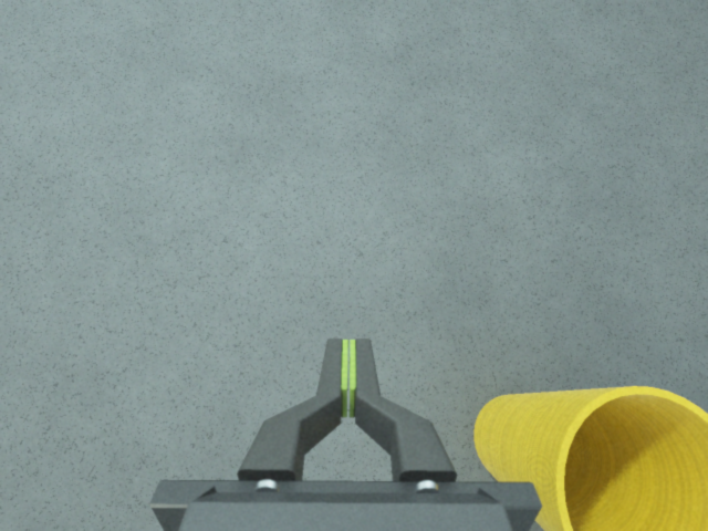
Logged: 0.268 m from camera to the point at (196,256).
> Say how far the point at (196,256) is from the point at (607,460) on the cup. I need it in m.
0.291 m
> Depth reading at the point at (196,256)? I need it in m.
0.268 m
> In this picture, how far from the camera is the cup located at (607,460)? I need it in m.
0.203 m
